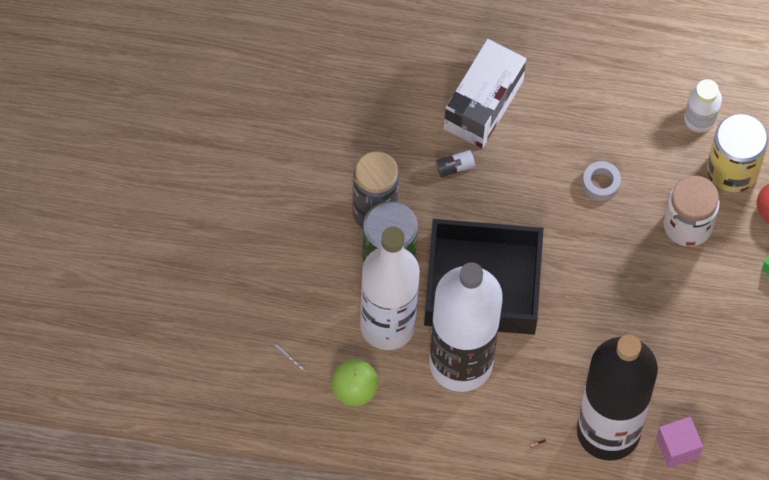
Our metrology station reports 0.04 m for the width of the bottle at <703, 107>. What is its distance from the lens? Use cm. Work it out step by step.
True size ≈ 4.0 cm (from the question)
Edges: (688, 102), (718, 109)
Size in the image = √((718 - 688)² + (109 - 102)²) = 31 px
Focal length ≈ 3330 px
Depth = focal length × true size / size in the image = 3330 × 4.0 / 31 = 429.7 cm
